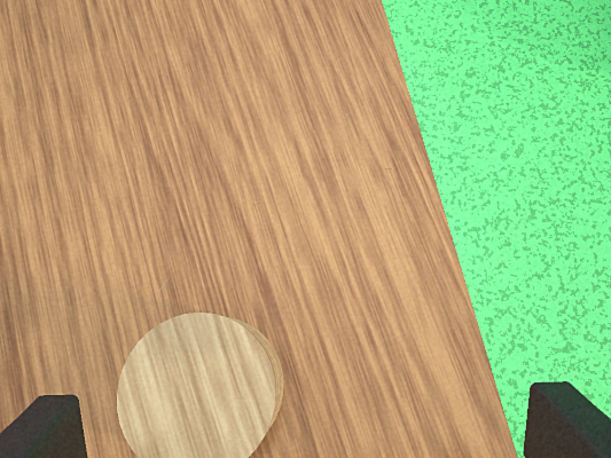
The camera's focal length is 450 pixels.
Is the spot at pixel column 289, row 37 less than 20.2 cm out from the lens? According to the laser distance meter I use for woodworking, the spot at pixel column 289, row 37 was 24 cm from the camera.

nope

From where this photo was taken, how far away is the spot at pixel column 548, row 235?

20.8 cm

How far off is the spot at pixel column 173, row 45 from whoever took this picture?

24.2 cm

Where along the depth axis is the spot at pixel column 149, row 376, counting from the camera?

16.9 cm

